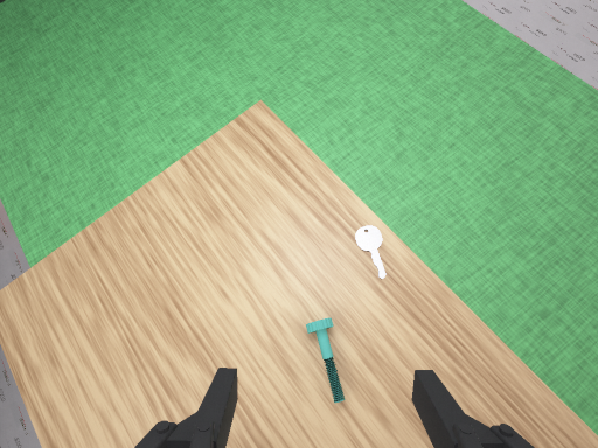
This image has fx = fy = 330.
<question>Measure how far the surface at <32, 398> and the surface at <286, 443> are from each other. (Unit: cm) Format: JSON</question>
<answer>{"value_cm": 25}</answer>
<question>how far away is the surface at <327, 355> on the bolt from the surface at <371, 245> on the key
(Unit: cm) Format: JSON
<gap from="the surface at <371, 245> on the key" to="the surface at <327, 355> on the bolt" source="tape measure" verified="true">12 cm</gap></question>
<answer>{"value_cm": 12}</answer>
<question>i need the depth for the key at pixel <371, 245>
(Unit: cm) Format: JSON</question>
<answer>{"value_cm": 35}</answer>
